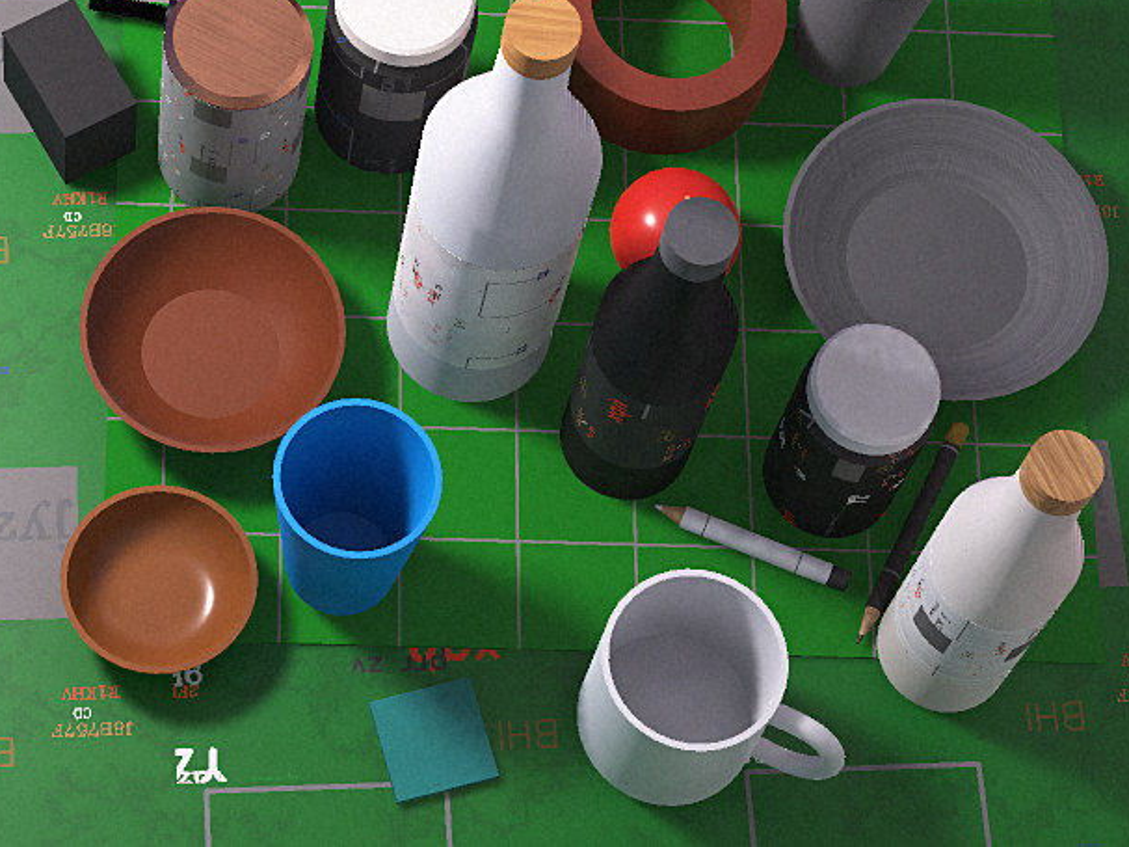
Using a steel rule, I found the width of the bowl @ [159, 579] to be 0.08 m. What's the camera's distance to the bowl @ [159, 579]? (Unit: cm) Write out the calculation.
Actual size ≈ 8.0 cm, as given
Opposite edges: (90, 647), (226, 511)
Apparent size = √((226 - 90)² + (647 - 511)²) = 192 px
Focal length ≈ 3720 px
Distance = focal length × actual size / apparent size = 3720 × 8.0 / 192 = 155.0 cm
